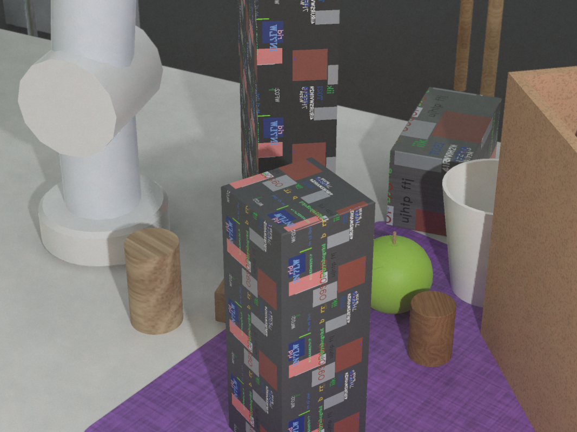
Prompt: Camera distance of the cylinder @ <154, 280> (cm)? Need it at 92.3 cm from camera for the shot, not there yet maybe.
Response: about 89.4 cm

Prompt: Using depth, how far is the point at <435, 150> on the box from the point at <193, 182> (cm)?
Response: about 23.8 cm

